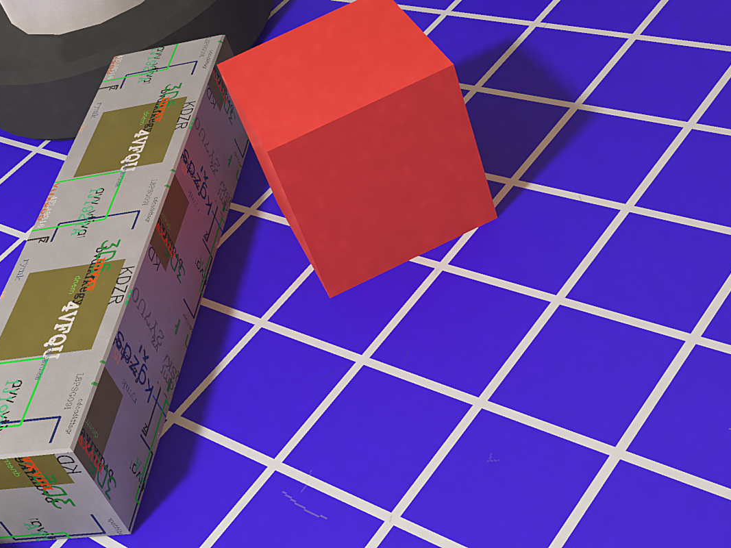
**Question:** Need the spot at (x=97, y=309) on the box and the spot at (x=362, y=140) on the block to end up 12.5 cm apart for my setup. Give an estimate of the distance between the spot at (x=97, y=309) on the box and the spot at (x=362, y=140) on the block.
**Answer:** 8.9 cm.

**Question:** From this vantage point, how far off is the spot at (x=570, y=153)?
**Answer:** 39.2 cm.

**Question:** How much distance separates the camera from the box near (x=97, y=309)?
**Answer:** 34.1 cm.

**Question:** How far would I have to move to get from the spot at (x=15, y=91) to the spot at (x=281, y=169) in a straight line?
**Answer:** 18.2 cm.

